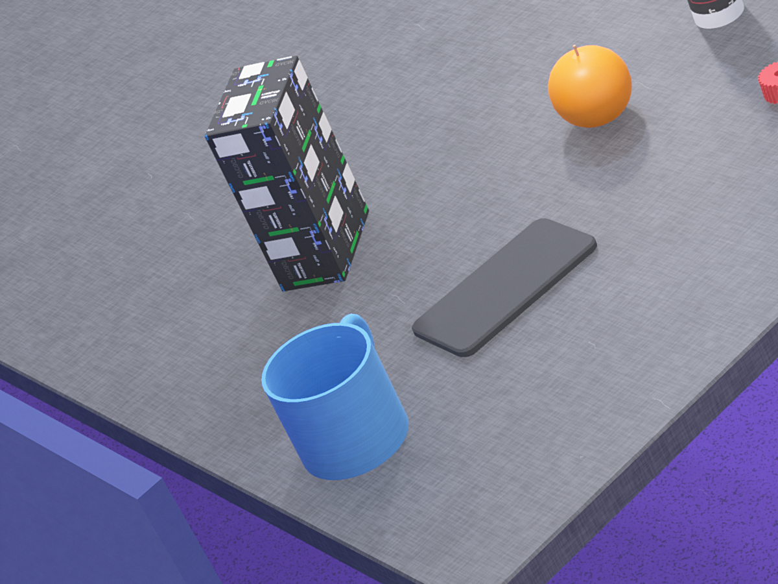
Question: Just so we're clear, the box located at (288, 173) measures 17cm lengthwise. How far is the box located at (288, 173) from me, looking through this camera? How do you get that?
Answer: Actual size ≈ 17.0 cm (your figure)
Endpoints: (238, 68), (337, 282)
Size in pixels = √((337 - 238)² + (282 - 68)²) = 236 px
Focal length ≈ 2450 px
Depth = focal length × actual size / size in pixels = 2450 × 17.0 / 236 = 176.5 cm
